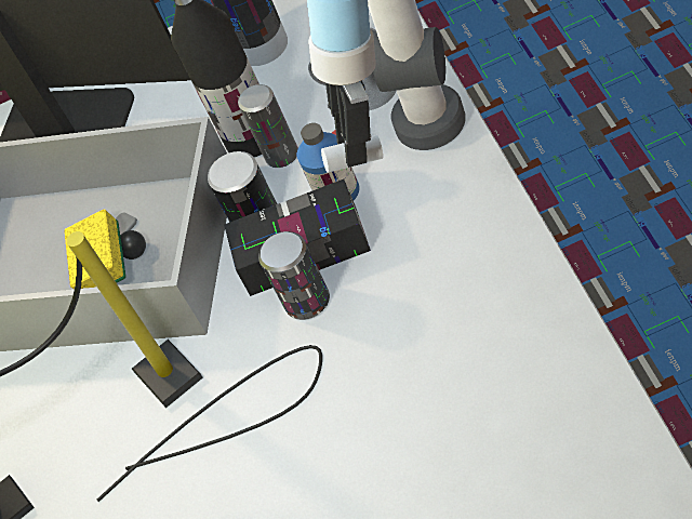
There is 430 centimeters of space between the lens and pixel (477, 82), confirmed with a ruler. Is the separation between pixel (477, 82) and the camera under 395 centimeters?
no

